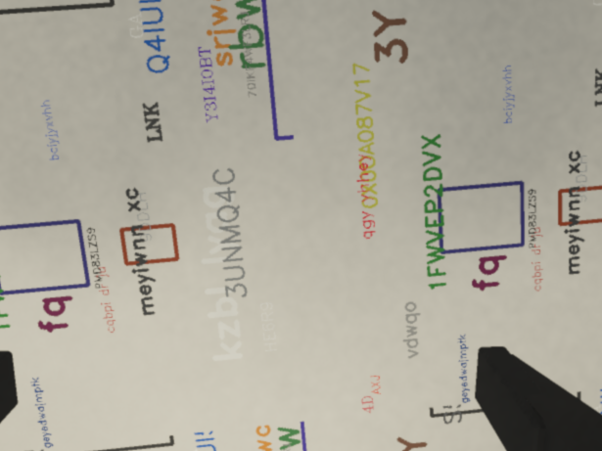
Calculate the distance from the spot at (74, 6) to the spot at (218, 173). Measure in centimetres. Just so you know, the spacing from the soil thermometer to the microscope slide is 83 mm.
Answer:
6
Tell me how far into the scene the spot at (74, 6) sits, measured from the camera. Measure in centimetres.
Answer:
15.9
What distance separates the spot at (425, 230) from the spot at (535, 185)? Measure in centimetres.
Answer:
3.7
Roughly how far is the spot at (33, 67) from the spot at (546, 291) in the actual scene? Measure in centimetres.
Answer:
16.6
